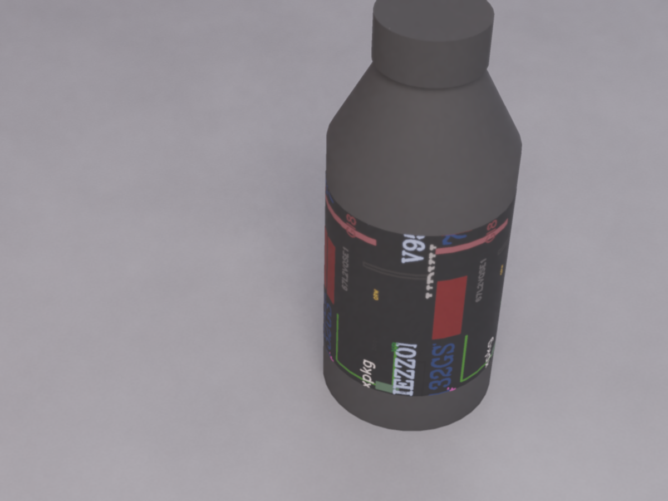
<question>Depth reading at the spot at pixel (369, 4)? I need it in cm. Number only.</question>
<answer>56.2</answer>
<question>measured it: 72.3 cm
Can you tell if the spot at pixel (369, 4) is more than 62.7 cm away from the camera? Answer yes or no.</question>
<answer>yes</answer>
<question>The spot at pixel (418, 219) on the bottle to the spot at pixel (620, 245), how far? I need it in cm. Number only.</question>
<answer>18.5</answer>
